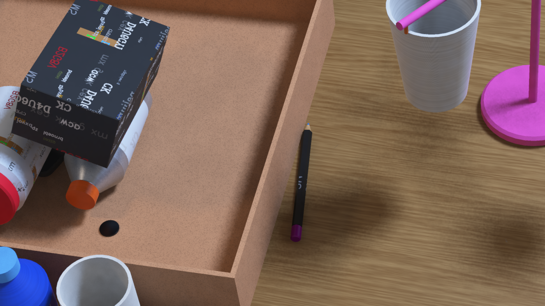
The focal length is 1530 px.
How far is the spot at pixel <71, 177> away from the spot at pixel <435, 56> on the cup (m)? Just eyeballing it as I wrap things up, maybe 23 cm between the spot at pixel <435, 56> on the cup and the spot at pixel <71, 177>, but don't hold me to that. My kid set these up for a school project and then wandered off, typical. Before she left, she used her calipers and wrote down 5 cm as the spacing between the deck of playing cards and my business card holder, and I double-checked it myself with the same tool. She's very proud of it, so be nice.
0.41 m

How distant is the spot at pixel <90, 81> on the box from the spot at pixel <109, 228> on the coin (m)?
0.16 m

